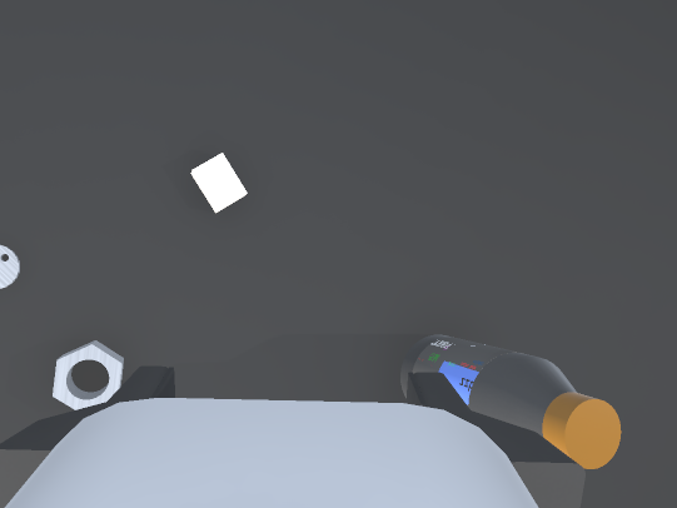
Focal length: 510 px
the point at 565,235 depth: 39 centimeters
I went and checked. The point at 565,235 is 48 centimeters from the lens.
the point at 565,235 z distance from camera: 48 centimeters
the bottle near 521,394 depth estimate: 31 centimeters
